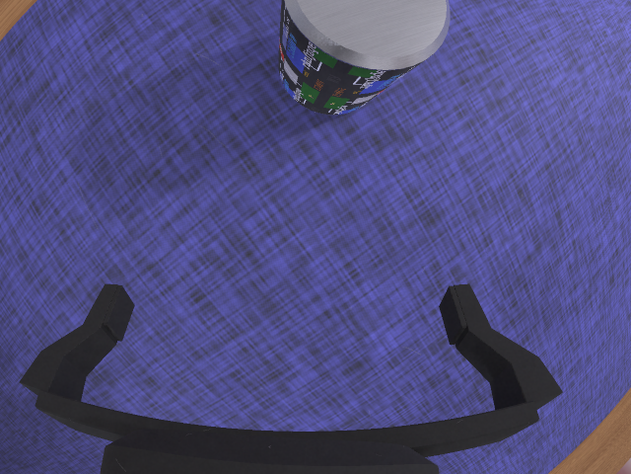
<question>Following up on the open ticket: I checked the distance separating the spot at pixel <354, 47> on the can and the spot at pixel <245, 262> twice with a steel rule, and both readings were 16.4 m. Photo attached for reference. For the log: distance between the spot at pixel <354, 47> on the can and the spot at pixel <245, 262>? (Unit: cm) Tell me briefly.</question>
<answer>It looks closer to 16.4 centimeters, so I'd double-check that 16.4 m.</answer>
